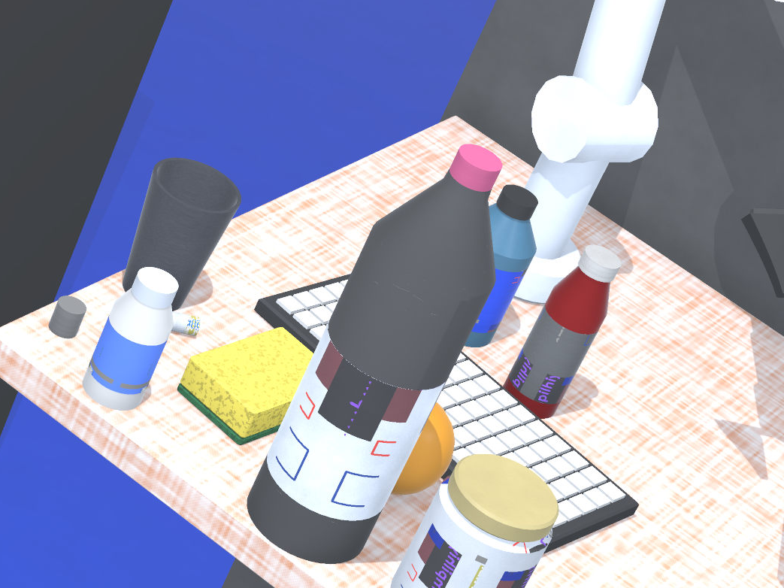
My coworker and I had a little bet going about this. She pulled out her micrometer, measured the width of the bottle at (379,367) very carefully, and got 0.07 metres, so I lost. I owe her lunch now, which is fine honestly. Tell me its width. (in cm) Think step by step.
Physical size ~ 7.0 cm (given)
Answer: 7.0 cm
